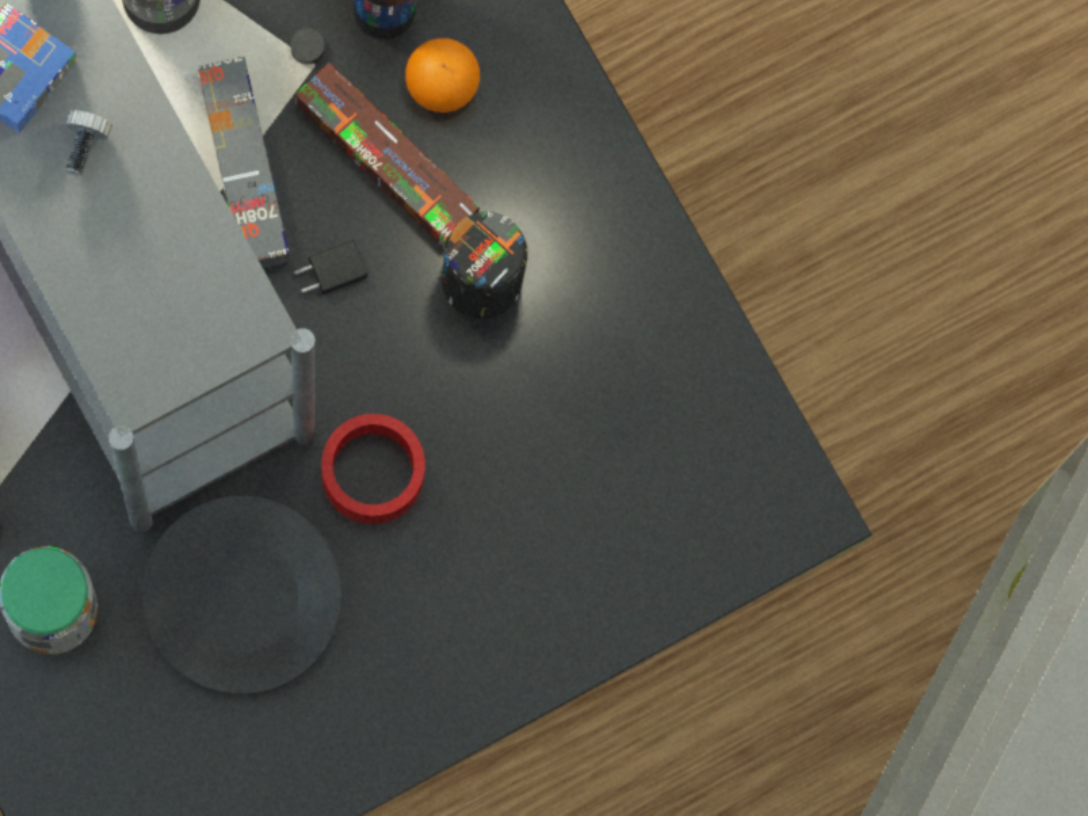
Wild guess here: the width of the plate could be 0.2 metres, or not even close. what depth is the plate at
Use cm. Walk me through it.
True size ≈ 18.4 cm
Edges: (142, 595), (340, 595)
Apparent size = 340 − 142 = 198 px
Focal length ≈ 4450 px
Distance = focal length × true size ÷ apparent size = 4450 × 18.4 ÷ 198 = 413.5 cm
